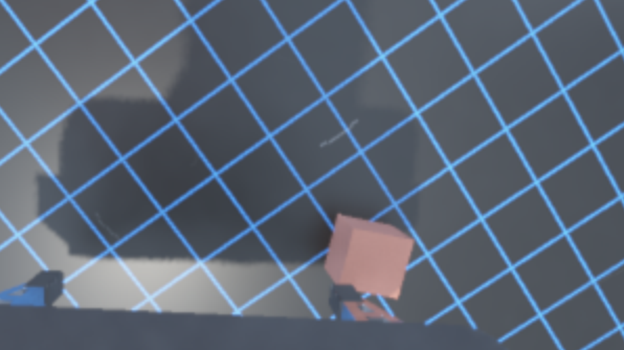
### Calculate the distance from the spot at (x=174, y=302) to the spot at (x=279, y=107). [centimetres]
8.6 centimetres

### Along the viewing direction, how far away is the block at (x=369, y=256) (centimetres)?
16.8 centimetres

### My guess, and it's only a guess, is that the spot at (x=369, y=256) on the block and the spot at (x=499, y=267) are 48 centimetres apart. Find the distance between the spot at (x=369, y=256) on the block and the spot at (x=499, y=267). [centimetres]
6.5 centimetres

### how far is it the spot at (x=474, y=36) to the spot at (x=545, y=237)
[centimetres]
8.4 centimetres

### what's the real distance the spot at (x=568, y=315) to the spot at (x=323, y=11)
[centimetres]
15.8 centimetres

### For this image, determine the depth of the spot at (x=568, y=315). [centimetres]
21.3 centimetres

